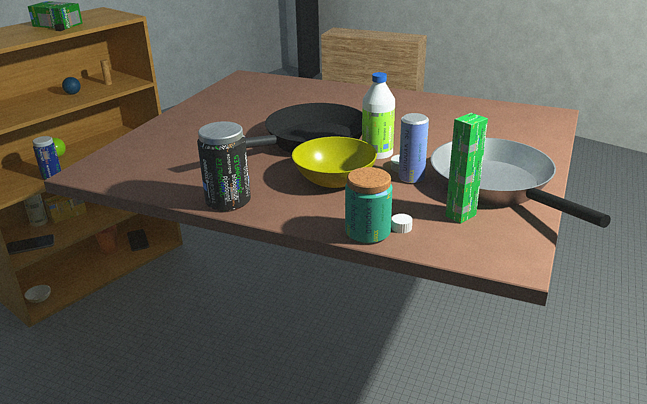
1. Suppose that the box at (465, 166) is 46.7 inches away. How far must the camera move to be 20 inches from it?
26.7 inches.
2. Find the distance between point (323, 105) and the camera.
68.1 inches.
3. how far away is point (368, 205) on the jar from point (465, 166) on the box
8.4 inches.
